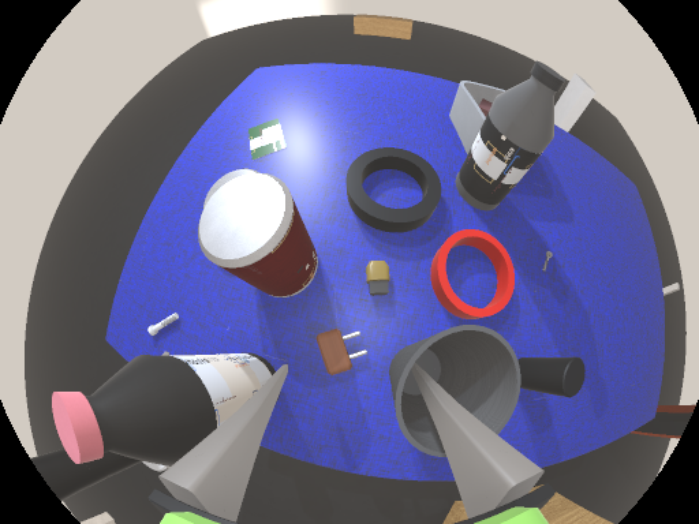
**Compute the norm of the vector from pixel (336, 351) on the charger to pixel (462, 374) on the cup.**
11.1 cm.

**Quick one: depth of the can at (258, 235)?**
13.4 cm.

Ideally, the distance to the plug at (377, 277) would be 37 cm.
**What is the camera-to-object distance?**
21.9 cm.

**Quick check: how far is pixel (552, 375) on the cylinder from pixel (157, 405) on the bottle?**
27.2 cm.

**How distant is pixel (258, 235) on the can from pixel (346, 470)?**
23.7 cm.

